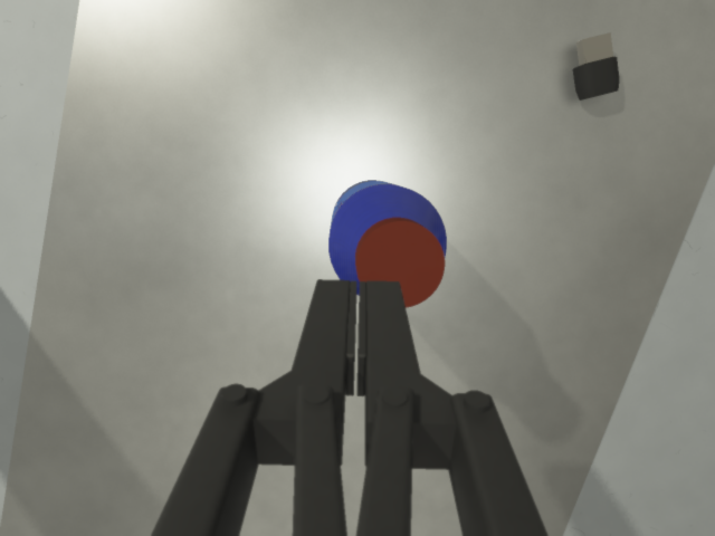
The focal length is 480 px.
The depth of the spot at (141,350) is 31.4 cm.
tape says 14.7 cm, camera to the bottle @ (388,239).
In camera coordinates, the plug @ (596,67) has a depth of 25.2 cm.
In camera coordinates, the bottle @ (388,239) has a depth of 14.7 cm.
